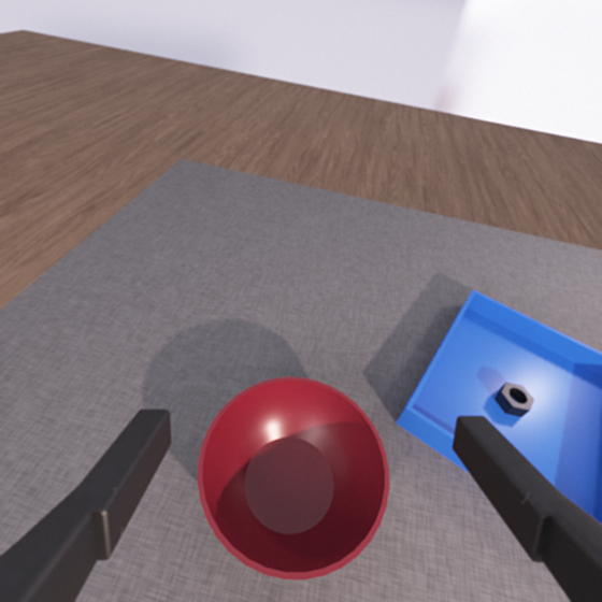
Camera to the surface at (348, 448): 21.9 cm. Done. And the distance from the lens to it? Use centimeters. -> 21.9 cm
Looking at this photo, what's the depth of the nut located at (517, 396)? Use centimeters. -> roughly 27.4 cm
